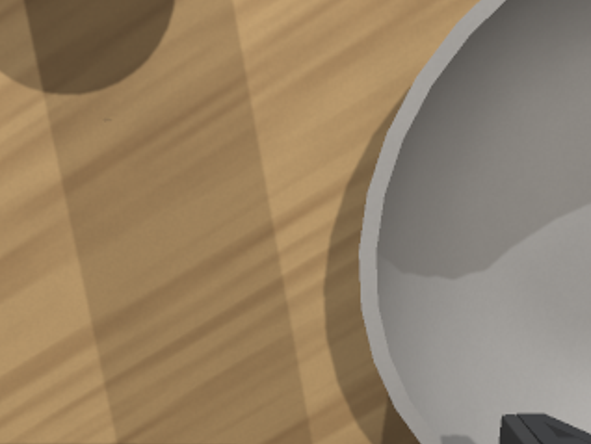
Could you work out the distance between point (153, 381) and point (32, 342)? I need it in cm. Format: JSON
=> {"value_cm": 2.6}
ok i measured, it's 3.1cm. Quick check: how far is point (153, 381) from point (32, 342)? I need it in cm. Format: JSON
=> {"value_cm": 3.1}
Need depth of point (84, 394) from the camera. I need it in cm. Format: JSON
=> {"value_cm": 22.9}
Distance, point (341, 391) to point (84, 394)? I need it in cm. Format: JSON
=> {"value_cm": 6.3}
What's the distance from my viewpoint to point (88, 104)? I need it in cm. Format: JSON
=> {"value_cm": 20.8}
